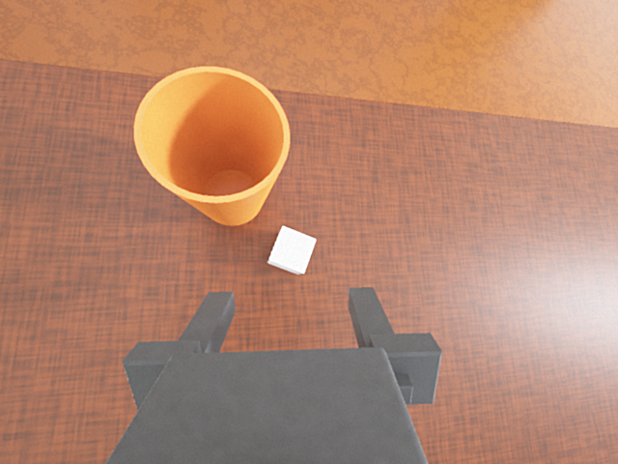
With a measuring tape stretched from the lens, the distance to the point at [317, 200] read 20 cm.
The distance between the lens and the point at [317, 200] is 20 cm.
